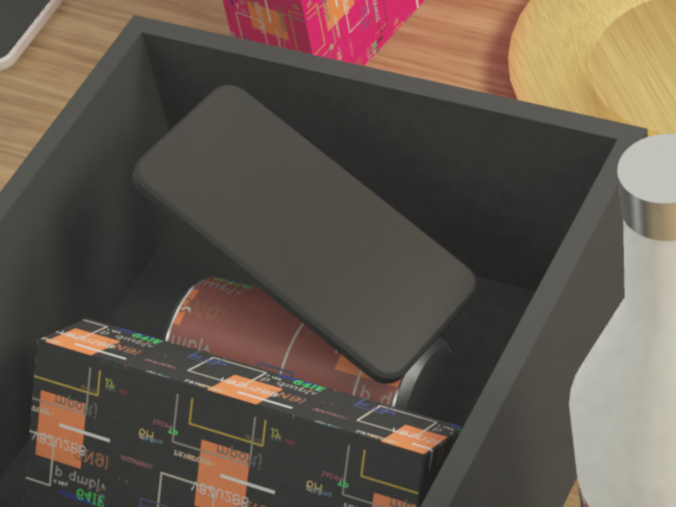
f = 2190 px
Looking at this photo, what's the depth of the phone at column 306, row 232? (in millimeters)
About 952 mm.
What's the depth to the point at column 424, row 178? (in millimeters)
I'd estimate 1022 mm.
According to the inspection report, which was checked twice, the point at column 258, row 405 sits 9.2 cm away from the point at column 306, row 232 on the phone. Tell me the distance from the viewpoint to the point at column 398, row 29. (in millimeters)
The camera is 1160 mm from the point at column 398, row 29.
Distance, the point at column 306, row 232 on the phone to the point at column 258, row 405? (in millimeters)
That's given as 92 mm.
